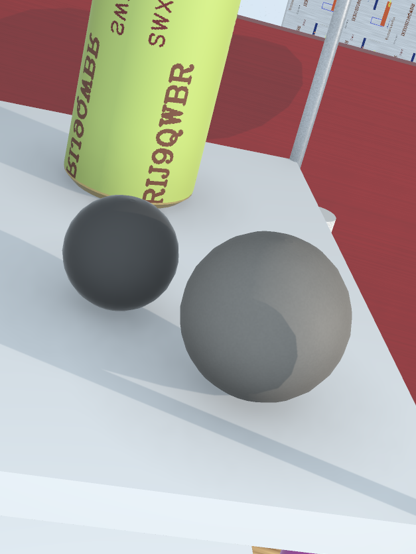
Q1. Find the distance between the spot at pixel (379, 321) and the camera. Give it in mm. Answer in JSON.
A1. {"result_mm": 970}

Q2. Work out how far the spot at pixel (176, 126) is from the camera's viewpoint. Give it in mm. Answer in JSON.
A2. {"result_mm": 403}

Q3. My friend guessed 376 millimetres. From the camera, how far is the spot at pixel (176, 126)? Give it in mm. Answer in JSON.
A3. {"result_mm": 403}

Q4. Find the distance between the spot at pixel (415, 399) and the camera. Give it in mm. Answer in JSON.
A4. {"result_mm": 1005}

